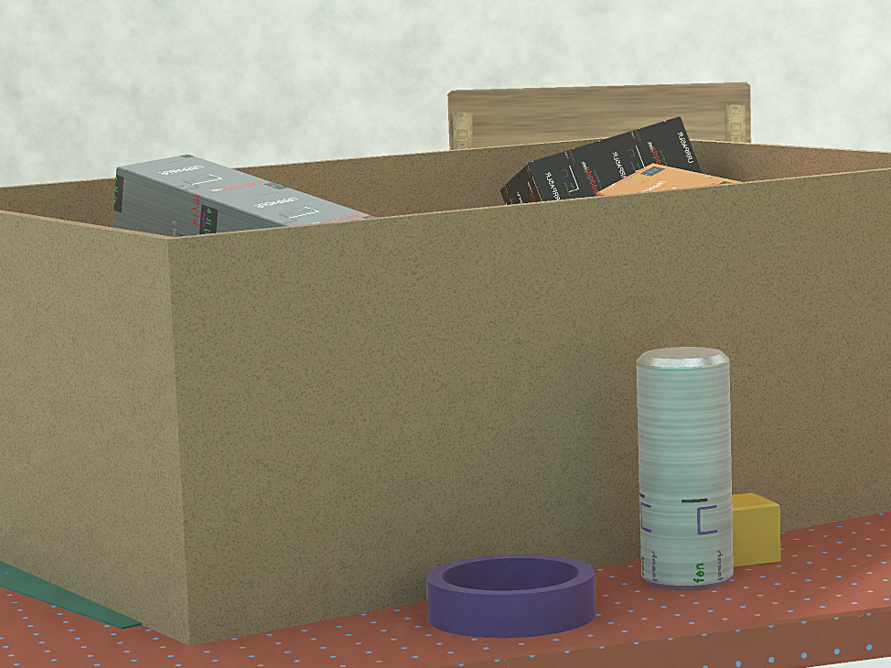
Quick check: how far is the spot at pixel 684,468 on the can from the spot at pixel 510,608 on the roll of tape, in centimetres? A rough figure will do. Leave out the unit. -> 14
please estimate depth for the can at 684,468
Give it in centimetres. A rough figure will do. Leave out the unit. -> 146
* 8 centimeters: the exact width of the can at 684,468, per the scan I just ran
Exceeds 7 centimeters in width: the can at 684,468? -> yes
